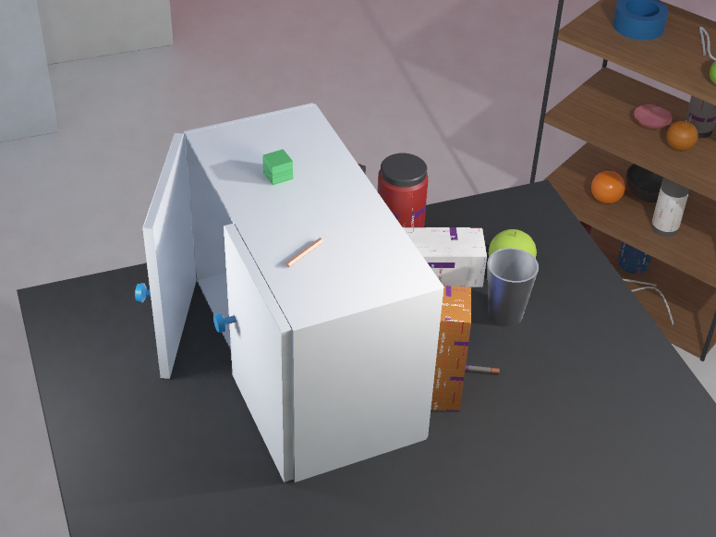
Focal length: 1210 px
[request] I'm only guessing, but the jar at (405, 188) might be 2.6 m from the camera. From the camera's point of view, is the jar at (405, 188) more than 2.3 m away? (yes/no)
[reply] No.
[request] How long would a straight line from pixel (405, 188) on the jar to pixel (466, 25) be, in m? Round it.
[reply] As the crow flies, pixel (405, 188) on the jar to pixel (466, 25) is 2.2 m.
